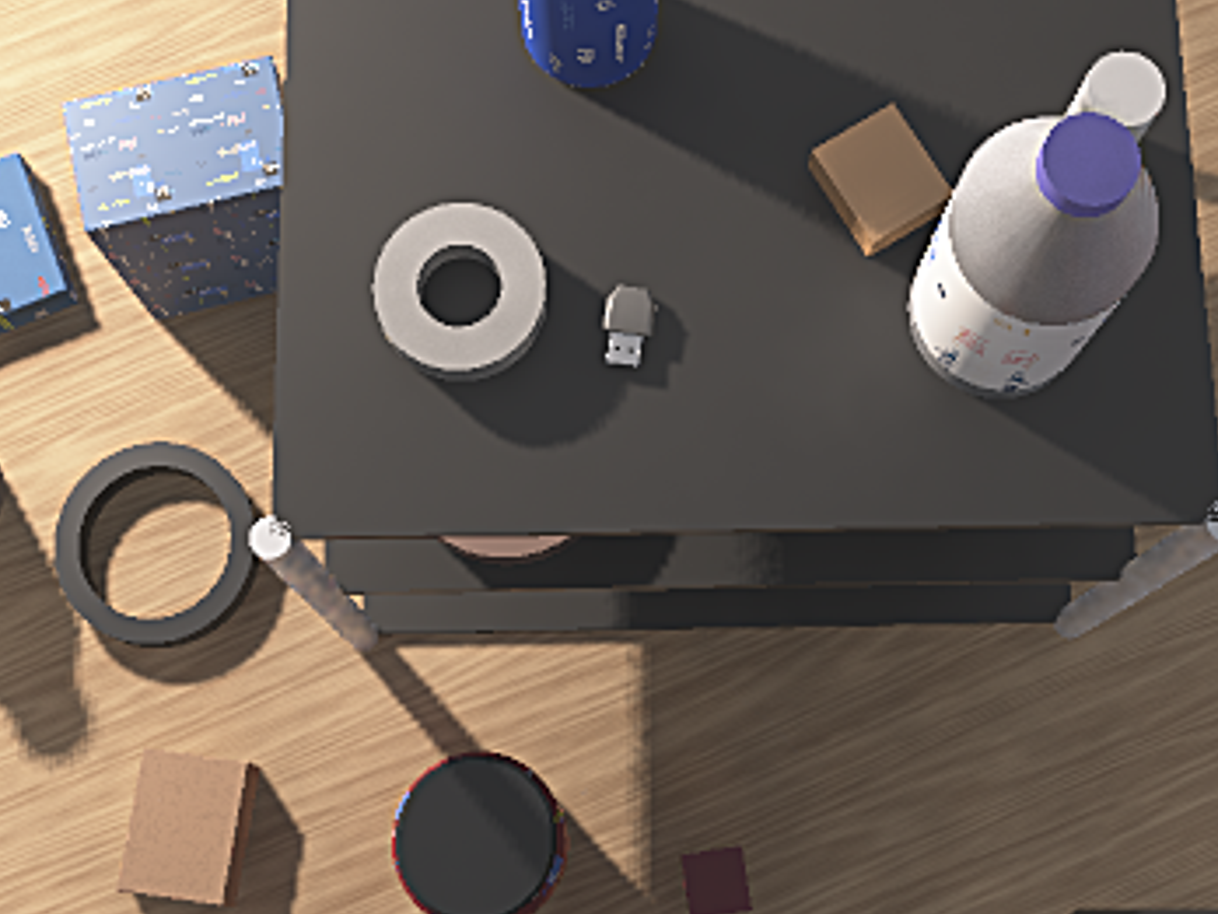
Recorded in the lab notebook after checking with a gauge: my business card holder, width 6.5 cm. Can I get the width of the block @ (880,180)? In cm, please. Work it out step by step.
Distance ~ 89.6 cm
Edges: (836, 209), (923, 151)
Size in pixels = sqrt((923 - 836)**2 + (209 - 151)**2) = 105 px
Focal length ~ 2350 px
Real size = distance * size in pixels / focal length = 89.6 * 105 / 2350 = 4.0 cm
